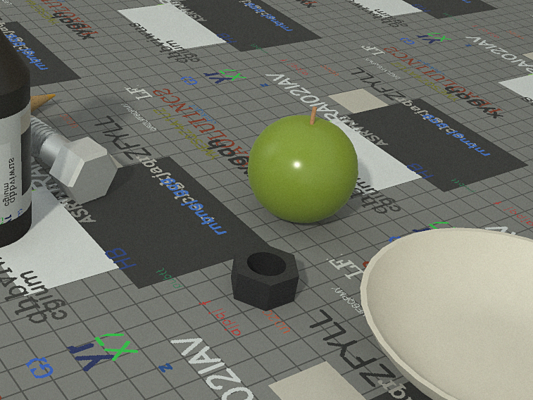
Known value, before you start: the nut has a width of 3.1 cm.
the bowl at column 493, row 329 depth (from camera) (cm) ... 42.3
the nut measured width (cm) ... 3.1
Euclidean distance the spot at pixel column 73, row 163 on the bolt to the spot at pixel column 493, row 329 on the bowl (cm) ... 22.1
